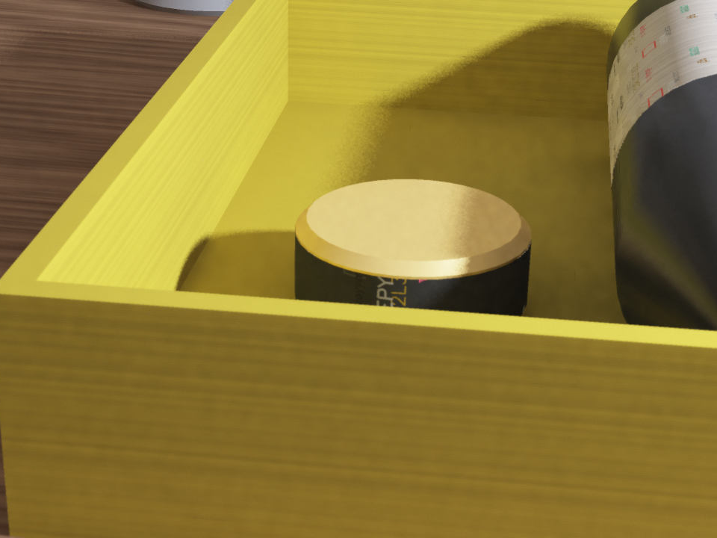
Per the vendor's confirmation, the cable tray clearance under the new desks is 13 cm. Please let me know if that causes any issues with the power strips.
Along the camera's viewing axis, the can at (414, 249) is 52.7 cm out.
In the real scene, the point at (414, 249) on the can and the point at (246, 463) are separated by 13.7 cm, point to point.
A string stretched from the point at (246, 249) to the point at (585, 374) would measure 24.7 cm.
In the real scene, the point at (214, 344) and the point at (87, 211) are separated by 7.8 cm, point to point.
